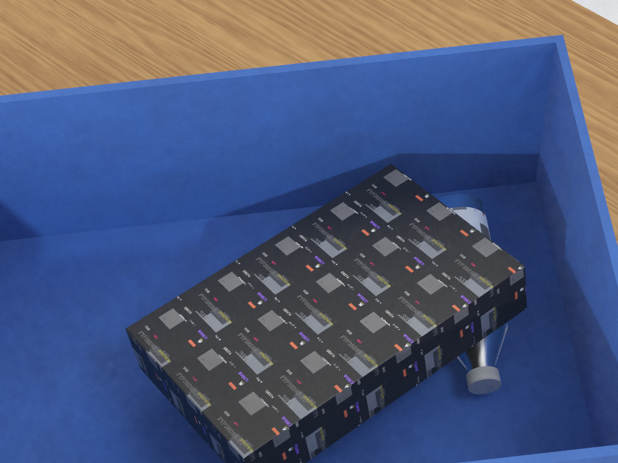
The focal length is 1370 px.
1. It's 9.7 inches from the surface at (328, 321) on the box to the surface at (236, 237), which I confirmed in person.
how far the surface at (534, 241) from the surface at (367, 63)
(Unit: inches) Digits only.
11.8
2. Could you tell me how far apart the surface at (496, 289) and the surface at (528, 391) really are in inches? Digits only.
5.7
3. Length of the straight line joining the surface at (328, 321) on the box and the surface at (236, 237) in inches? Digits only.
9.7
